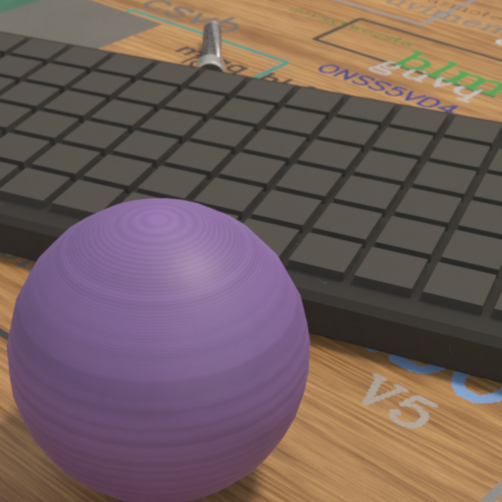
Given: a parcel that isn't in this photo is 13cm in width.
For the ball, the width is 6.4cm.
